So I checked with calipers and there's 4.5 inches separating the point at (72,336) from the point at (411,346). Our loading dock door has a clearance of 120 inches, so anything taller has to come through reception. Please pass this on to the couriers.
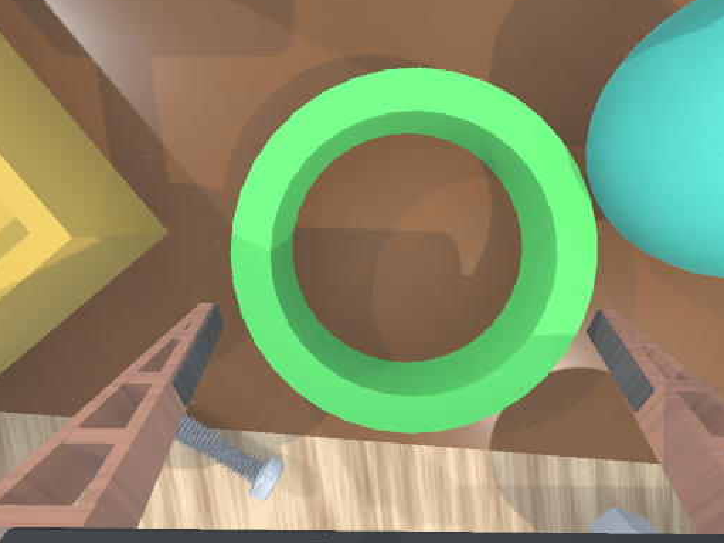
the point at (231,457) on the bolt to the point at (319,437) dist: 1.1 inches
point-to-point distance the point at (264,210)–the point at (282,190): 0.3 inches
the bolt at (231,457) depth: 4.8 inches
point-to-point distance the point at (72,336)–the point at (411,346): 4.5 inches
